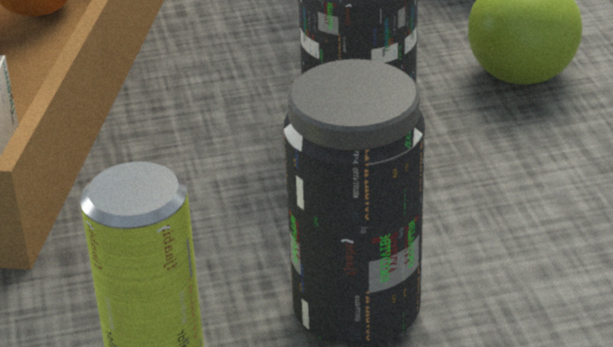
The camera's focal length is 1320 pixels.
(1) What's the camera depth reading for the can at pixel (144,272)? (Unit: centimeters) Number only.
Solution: 65
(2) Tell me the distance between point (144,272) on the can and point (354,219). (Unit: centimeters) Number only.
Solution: 11
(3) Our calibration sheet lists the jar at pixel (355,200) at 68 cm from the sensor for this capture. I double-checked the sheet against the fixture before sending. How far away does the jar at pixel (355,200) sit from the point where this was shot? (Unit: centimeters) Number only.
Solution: 68
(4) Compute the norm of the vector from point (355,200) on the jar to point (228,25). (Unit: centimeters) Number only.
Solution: 40
